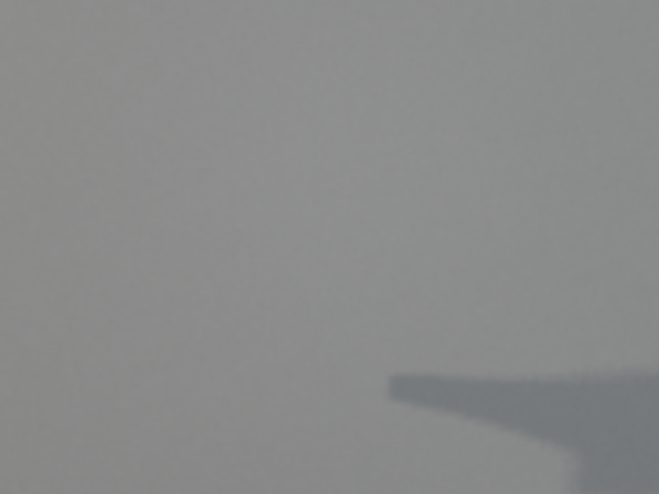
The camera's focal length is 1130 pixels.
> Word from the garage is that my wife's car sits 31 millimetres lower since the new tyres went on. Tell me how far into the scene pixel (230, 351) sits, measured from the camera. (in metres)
0.177 metres
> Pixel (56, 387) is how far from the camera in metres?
0.179 metres
